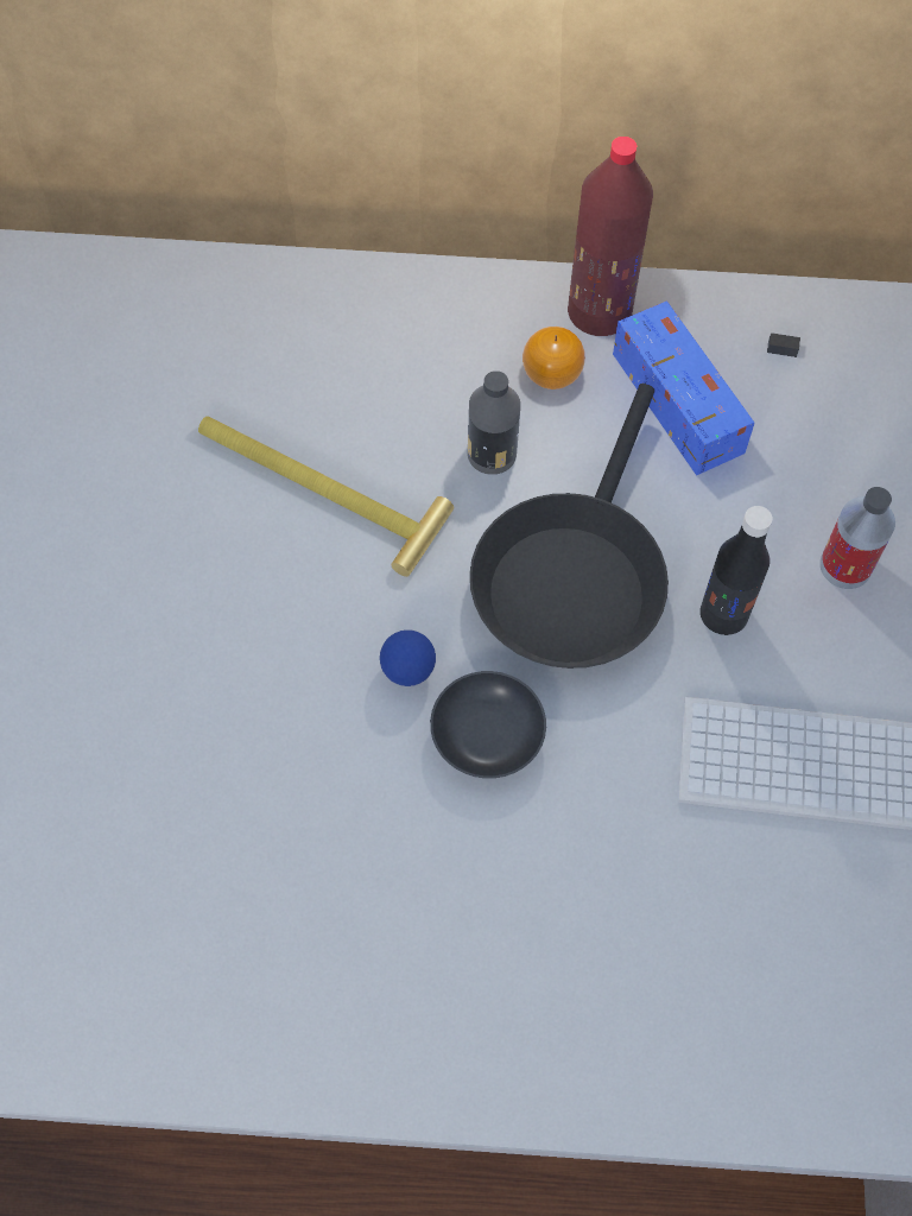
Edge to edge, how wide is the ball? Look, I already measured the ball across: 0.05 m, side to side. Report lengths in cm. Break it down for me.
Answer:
Real size = 5.0 cm (from the question)
There's nothing to calculate: the width is 5.0 cm.
